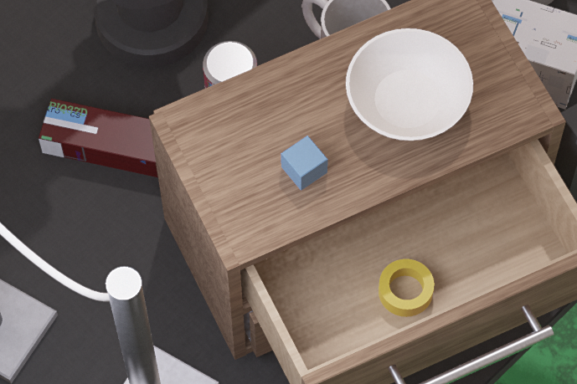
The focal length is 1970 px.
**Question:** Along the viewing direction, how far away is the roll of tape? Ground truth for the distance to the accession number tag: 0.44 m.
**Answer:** ~1.82 m

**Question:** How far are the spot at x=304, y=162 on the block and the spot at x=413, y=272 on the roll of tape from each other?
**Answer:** ~0.17 m

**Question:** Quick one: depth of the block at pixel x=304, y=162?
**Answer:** ~1.74 m

